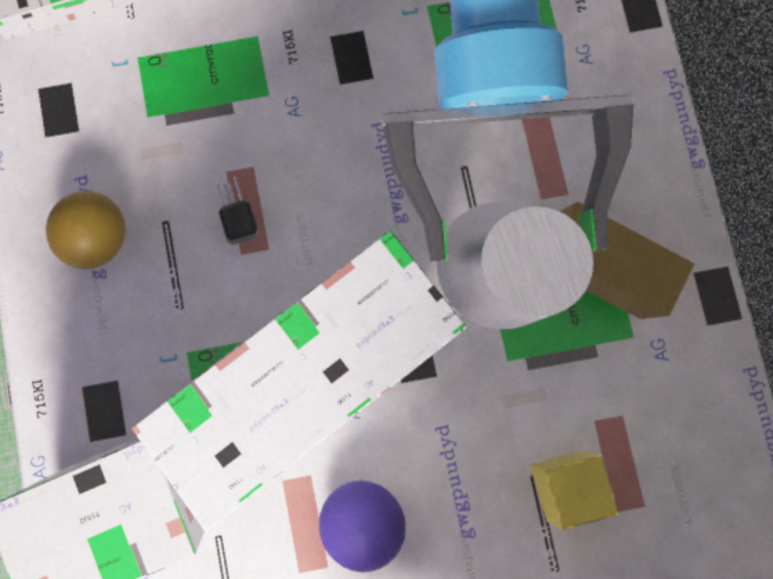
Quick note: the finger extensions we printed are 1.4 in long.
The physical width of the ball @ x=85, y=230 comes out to 2.1 in.
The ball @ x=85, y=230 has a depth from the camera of 25.3 in.
